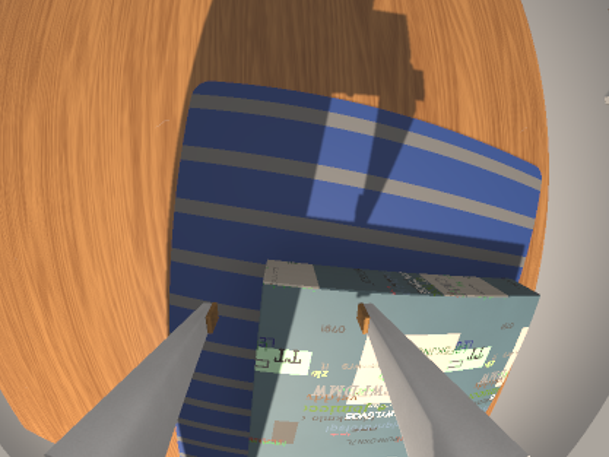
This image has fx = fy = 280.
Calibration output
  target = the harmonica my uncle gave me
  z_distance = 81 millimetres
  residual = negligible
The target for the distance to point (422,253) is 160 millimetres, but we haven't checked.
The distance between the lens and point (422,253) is 191 millimetres.
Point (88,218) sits 170 millimetres from the camera.
